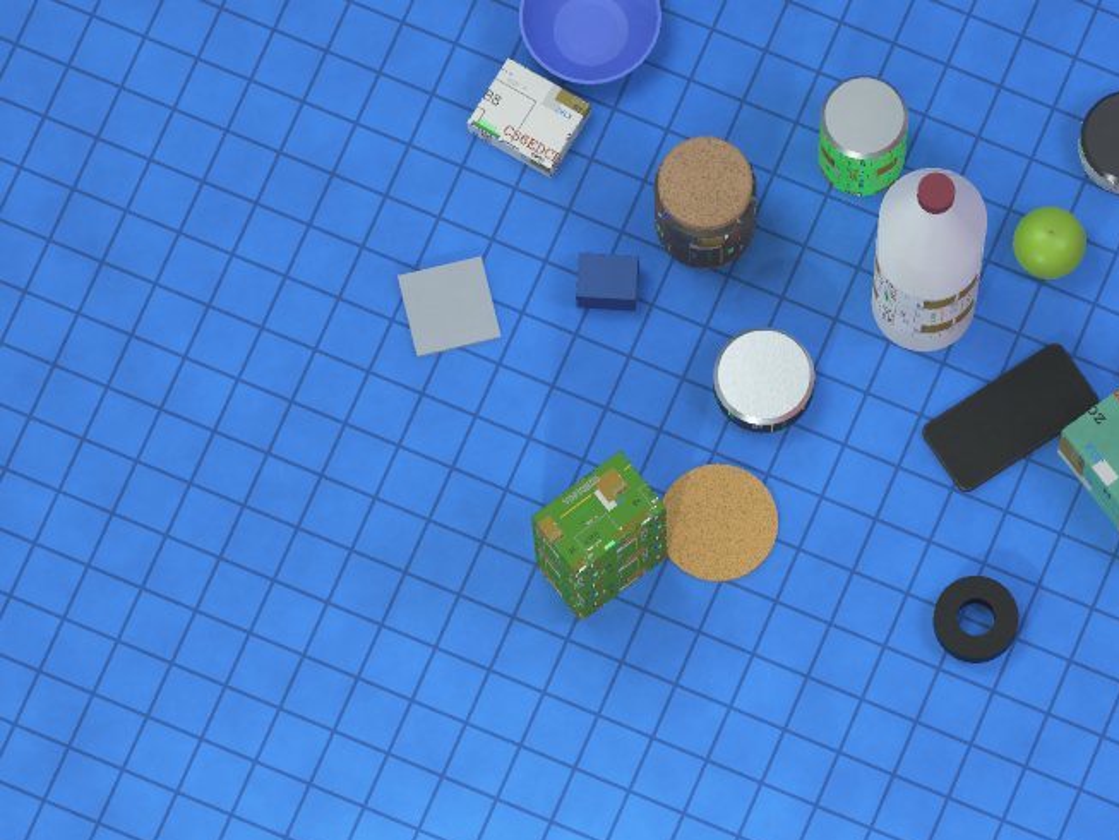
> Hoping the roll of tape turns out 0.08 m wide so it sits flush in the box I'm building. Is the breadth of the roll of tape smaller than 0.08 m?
yes
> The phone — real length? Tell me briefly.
0.14 m or so.
